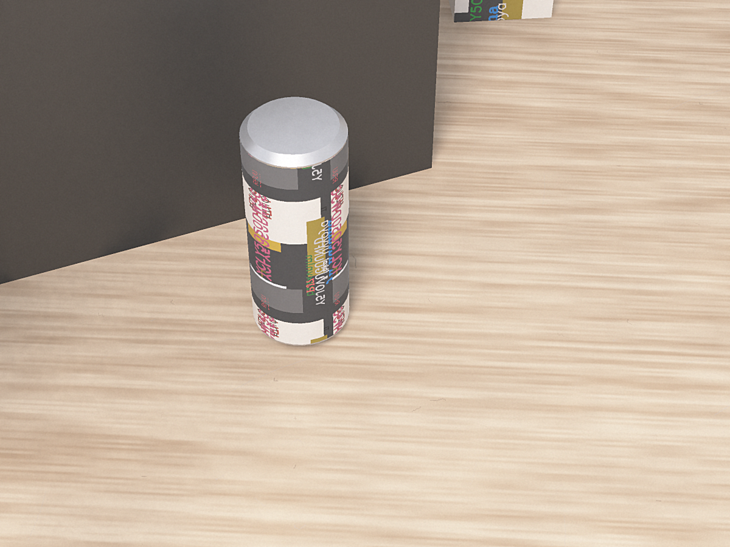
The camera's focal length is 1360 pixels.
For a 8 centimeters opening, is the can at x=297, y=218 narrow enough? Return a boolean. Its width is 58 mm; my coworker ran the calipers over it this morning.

True.

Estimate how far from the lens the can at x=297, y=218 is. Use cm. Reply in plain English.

The depth is 74.9 centimeters.

